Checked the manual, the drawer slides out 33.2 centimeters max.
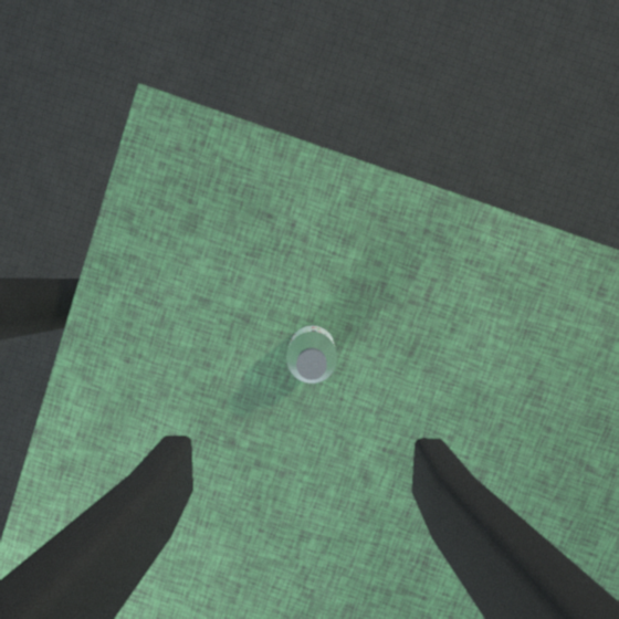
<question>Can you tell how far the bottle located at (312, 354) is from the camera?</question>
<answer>It's roughly 39.1 centimeters from the lens.</answer>
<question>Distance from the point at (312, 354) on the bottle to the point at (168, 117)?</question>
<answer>Just about 34.5 centimeters.</answer>
